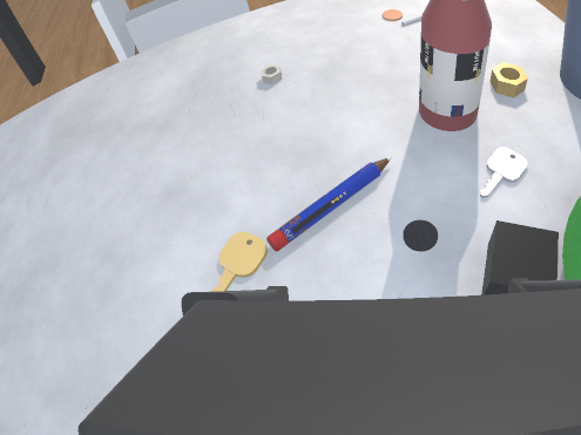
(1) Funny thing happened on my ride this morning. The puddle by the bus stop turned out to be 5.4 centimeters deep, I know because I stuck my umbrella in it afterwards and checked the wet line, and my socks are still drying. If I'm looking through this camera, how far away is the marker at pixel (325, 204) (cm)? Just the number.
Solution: 26.7
